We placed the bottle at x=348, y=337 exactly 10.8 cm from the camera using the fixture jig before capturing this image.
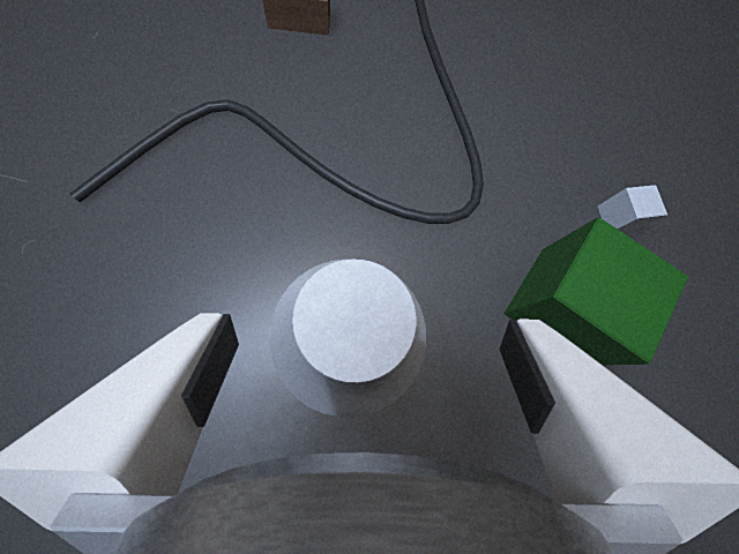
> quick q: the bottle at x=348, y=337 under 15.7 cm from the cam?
Yep
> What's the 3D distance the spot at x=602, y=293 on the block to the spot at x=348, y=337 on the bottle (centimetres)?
Approximately 18.7 cm
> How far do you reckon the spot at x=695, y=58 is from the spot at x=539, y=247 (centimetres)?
Approximately 30.3 cm
